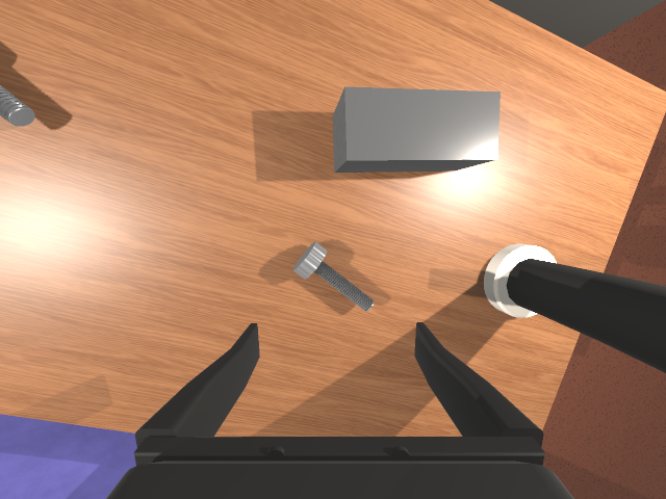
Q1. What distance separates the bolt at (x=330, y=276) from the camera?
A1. Roughly 0.285 m

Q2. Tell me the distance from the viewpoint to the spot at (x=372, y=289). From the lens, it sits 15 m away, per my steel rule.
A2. It looks closer to 0.321 m, so I'd double-check that 15 m.

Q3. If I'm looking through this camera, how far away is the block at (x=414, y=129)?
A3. Roughly 0.237 m

